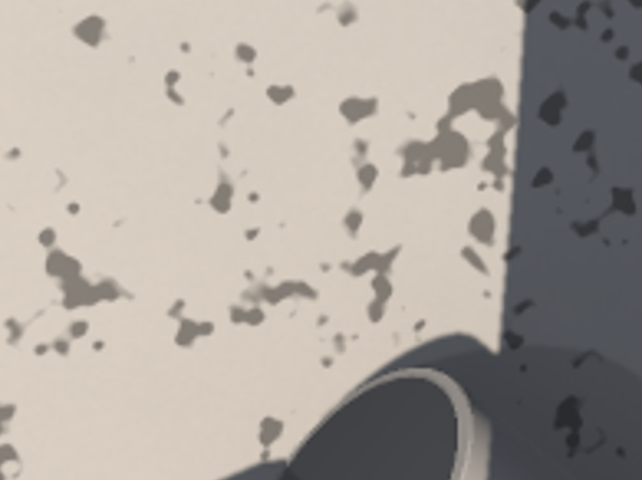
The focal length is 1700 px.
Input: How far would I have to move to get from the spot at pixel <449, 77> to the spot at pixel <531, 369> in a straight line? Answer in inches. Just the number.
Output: 1.1
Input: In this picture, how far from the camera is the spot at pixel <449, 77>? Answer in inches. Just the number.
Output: 5.6
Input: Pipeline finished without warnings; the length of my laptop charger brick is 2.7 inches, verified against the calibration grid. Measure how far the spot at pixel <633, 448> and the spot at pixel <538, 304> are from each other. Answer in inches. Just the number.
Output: 0.7
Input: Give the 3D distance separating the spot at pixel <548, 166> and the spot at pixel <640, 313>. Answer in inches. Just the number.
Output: 0.7
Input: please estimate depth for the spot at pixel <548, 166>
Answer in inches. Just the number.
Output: 5.8
